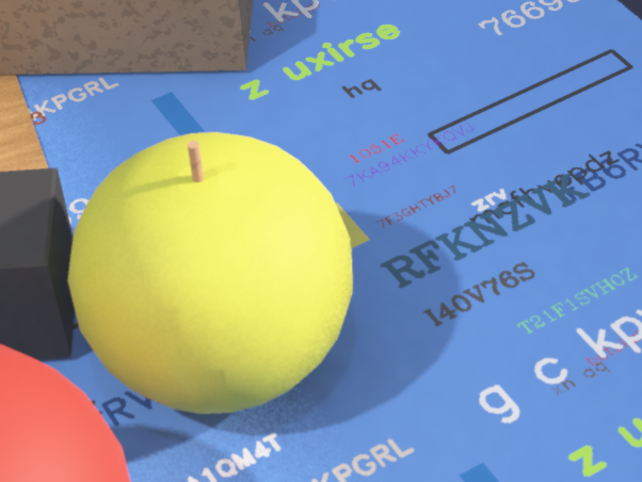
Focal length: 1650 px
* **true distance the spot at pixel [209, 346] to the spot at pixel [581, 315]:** 4 inches
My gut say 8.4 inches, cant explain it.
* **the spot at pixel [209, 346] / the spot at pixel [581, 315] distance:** 4 inches
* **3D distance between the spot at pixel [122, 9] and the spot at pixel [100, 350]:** 5 inches
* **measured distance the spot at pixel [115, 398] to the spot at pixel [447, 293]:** 3.4 inches
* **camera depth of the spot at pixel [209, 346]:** 13.7 inches
